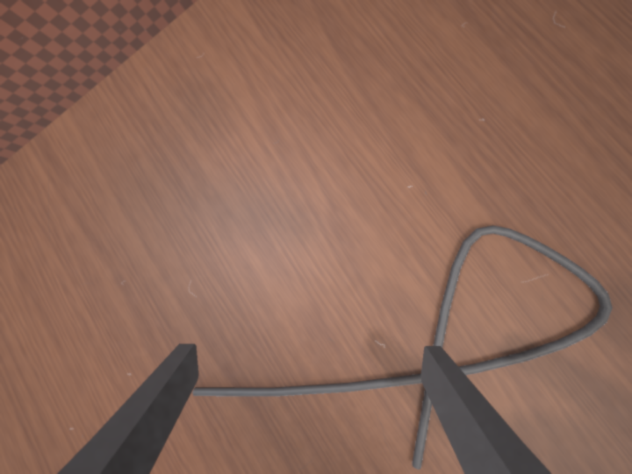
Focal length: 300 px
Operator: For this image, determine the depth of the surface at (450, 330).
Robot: about 23.8 cm
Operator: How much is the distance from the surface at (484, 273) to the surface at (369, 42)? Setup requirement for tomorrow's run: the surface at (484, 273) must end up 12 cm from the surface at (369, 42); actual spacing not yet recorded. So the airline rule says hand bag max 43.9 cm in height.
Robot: about 22.3 cm
